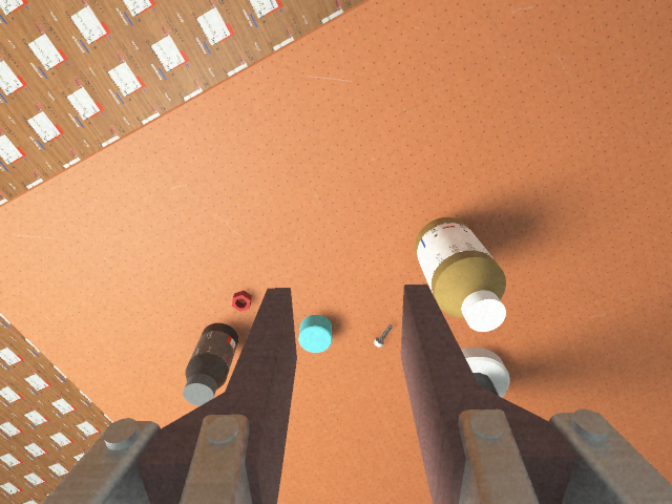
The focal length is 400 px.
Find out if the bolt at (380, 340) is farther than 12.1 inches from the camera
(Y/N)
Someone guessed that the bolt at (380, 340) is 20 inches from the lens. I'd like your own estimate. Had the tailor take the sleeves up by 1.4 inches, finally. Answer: Y.
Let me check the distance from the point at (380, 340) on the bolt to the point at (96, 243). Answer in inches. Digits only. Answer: 12.8
